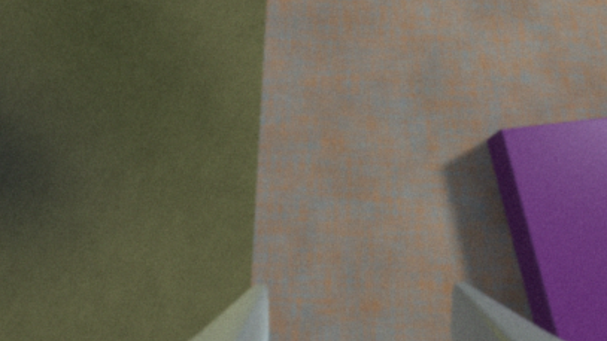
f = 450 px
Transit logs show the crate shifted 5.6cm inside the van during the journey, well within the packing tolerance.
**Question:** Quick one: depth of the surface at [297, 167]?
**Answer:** 27.4cm

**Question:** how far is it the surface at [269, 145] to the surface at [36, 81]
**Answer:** 107.4cm

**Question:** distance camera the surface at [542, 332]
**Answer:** 9.4cm

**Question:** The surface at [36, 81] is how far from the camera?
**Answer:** 113cm

